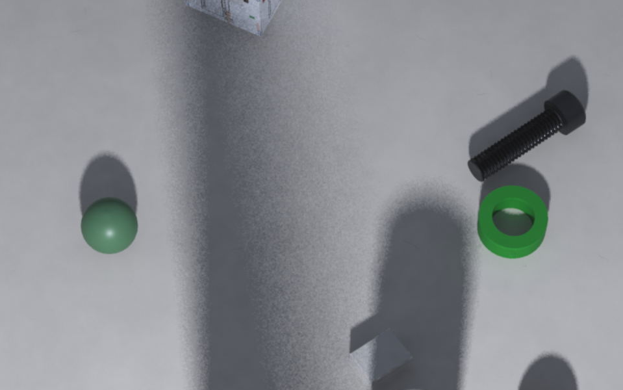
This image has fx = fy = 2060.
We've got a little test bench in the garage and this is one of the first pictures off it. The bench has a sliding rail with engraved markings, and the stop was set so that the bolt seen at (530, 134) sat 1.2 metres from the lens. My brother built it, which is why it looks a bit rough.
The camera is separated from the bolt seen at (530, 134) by 1.2 metres.
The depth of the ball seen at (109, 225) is 1.16 metres.
